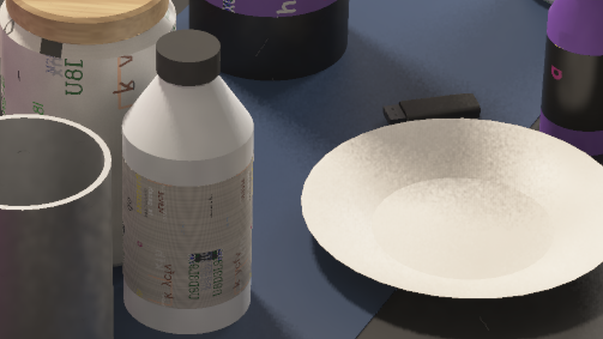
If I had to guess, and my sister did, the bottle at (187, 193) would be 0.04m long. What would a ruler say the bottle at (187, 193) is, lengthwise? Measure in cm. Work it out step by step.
Distance from the camera ≈ 155.9 cm
Edge pixels: (188, 30), (188, 333)
Apparent span = 333 − 30 = 303 px
Focal length ≈ 3290 px
True span = distance from the camera × apparent span ÷ focal length = 155.9 × 303 ÷ 3290 = 14.4 cm
